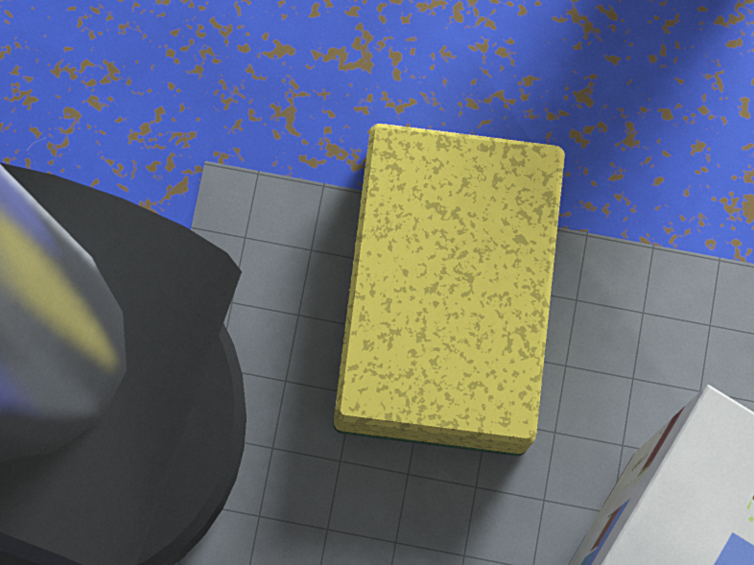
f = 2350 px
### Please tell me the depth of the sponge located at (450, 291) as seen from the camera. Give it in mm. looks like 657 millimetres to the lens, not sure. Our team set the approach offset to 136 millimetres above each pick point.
872 millimetres

